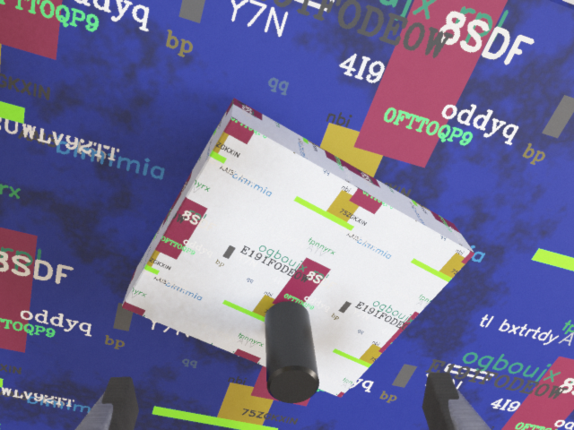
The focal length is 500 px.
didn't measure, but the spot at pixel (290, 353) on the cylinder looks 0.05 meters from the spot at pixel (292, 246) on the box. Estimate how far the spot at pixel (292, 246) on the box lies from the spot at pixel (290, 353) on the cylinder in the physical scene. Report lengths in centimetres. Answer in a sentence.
The Euclidean distance from the spot at pixel (290, 353) on the cylinder to the spot at pixel (292, 246) on the box measures 4.9cm.

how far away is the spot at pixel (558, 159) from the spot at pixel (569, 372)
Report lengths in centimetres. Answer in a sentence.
In the real scene, the spot at pixel (569, 372) and the spot at pixel (558, 159) are separated by 16.1cm, point to point.

